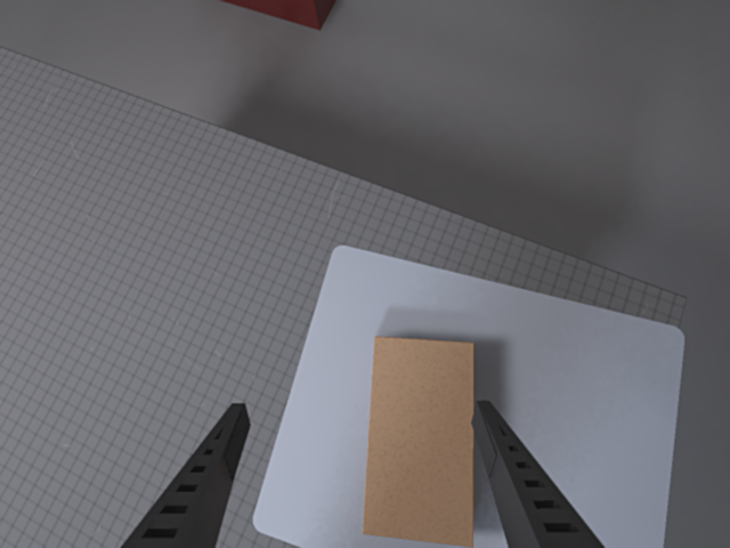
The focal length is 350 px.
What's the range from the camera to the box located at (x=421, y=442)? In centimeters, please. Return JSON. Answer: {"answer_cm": 26.9}
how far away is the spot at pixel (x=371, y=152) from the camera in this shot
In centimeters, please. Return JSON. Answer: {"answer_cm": 104.2}
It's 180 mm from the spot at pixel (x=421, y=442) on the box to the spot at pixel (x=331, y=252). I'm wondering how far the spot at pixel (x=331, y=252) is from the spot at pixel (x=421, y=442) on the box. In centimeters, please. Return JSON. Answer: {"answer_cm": 18}
